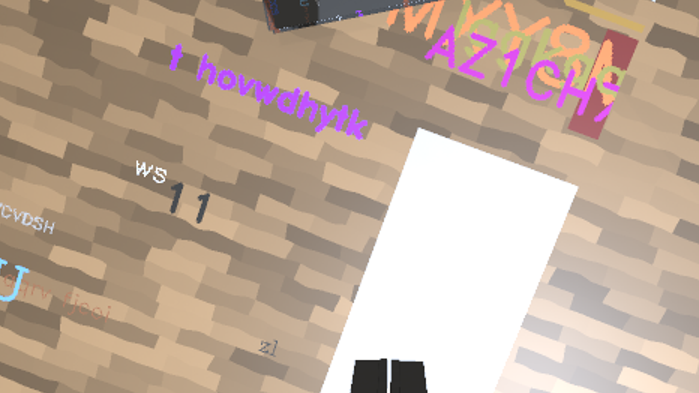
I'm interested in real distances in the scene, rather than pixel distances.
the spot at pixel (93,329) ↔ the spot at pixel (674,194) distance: 12.2 inches
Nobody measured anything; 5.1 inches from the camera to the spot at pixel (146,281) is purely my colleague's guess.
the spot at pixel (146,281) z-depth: 12.3 inches
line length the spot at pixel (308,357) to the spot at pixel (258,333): 1.1 inches
